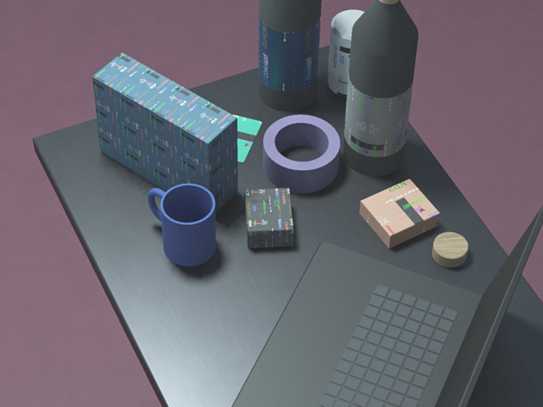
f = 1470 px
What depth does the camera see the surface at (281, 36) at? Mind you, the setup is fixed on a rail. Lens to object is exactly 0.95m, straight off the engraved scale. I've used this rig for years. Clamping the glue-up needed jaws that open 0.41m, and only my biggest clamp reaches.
0.95m.

